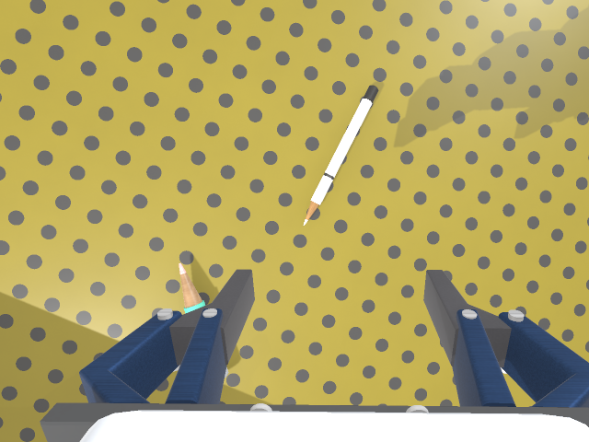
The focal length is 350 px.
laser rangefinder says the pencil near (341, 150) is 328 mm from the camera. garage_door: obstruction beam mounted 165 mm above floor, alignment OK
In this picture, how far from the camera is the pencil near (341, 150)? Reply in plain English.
You said it's 328 mm.
